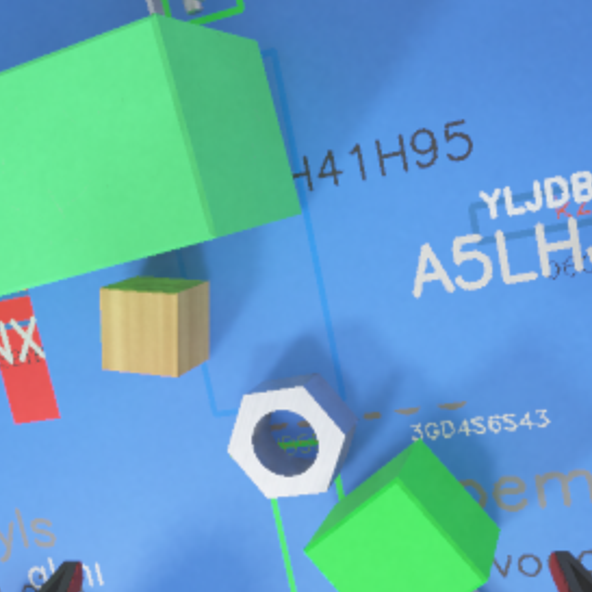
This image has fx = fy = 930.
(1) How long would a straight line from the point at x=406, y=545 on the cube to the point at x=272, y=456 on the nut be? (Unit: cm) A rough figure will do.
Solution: 6
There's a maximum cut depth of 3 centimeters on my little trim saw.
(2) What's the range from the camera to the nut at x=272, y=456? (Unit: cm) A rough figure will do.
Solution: 28
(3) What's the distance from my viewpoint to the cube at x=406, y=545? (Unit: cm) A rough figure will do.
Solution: 24
